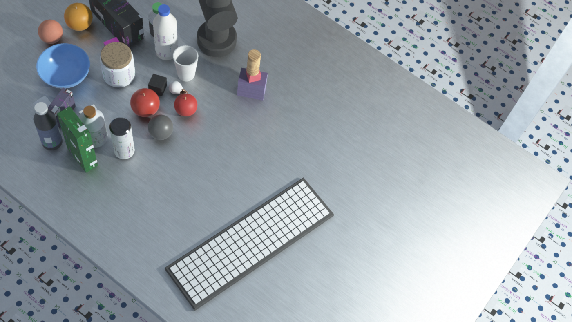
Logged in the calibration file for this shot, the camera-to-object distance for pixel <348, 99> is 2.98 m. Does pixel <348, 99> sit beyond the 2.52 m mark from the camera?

Yes

